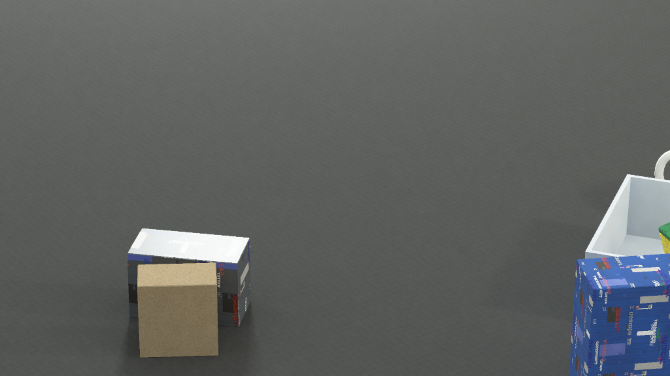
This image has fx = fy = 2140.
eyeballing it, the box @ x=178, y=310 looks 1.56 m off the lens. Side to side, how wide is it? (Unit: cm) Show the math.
Depth ≈ 215.2 cm
Edges: (137, 311), (217, 309)
Apparent size = √((217 - 137)² + (311 - 309)²) = 80 px
Actual size = depth · apparent size / focal length = 215.2 · 80 / 2140 = 8.0 cm
